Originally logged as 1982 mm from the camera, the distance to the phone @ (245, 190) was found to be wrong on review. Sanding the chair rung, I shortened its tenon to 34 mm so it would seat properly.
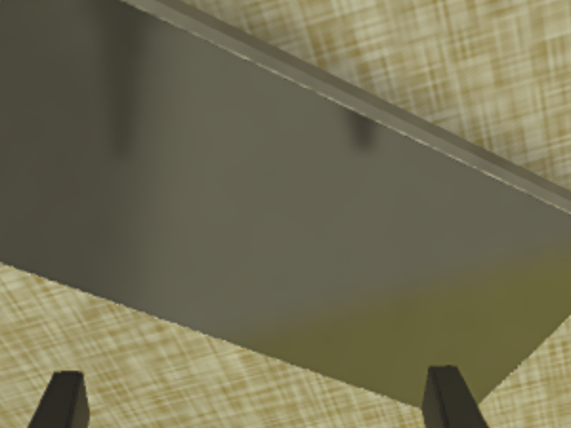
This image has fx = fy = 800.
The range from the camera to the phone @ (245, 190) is 157 mm.
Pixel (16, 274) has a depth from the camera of 178 mm.
